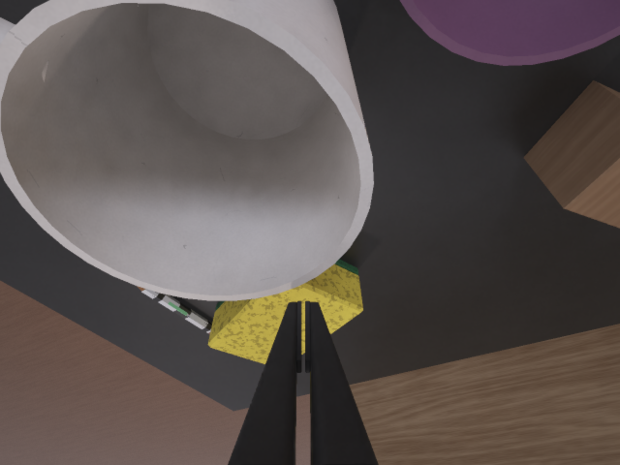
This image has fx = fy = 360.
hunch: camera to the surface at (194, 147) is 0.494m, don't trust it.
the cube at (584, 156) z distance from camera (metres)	0.163
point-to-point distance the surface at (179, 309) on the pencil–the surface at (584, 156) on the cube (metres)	0.27
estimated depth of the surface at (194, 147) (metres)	0.164
